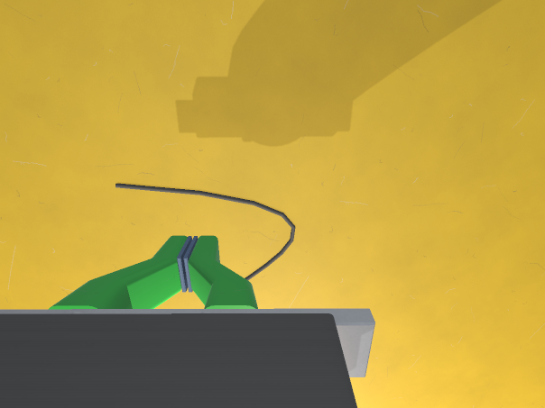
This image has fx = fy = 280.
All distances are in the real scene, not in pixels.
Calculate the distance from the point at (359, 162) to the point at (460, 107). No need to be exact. 9 cm
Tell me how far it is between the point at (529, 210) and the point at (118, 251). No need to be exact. 41 cm
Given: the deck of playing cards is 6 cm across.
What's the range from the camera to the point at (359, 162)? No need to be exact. 26 cm
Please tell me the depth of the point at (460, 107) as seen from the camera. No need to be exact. 24 cm
